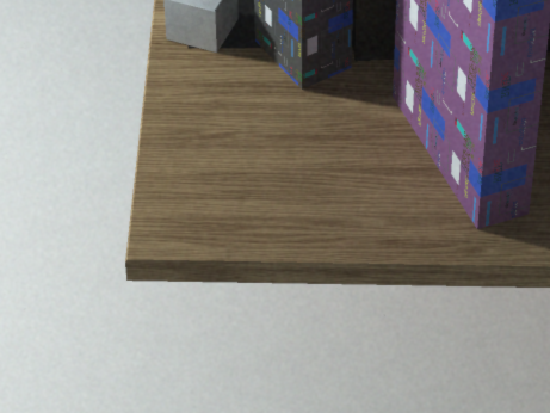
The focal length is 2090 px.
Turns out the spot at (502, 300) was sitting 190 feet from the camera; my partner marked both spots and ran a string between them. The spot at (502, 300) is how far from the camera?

That 190 feet doesn't fit this picture. I'd estimate 9.5 feet.

